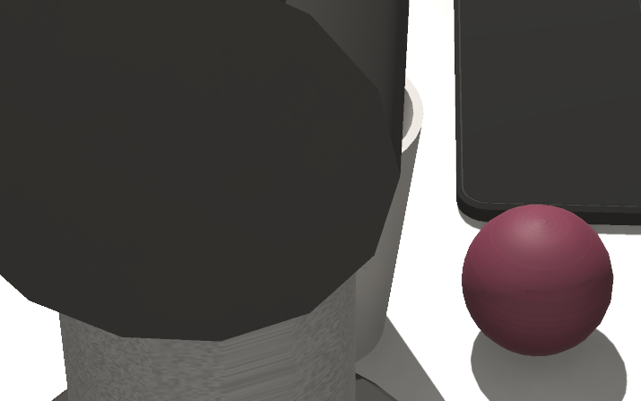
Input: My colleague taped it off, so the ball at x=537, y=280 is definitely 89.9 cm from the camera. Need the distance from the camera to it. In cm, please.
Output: 89.9 cm.
